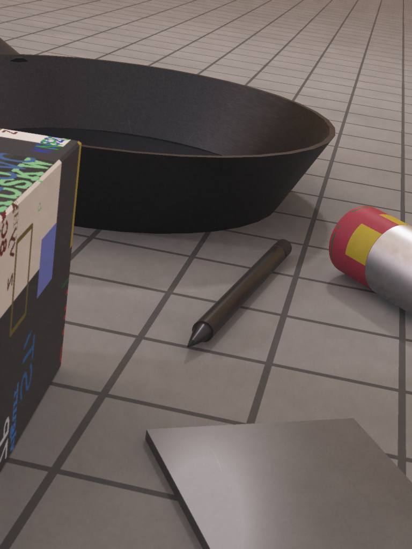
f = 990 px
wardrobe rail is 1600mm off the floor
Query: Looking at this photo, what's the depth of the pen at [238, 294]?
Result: 395mm
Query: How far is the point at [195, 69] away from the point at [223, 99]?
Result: 322mm
